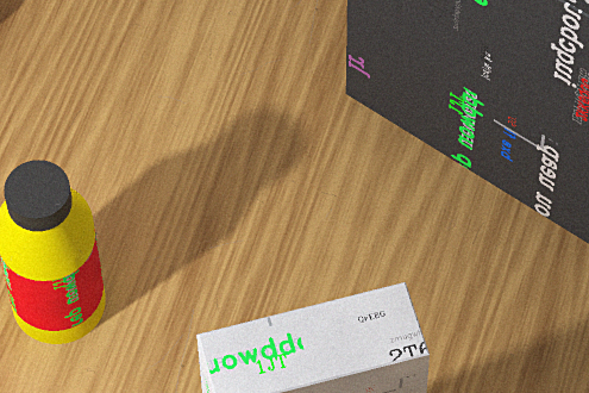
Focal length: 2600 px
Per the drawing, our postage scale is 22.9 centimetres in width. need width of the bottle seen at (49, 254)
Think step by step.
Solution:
Distance ≈ 120.0 cm
Opposite edges: (2, 261), (96, 242)
Span in pixels = √((96 − 2)² + (261 − 242)²) = 96 px
True span = distance × span in pixels / focal length = 120.0 × 96 / 2600 = 4.4 cm
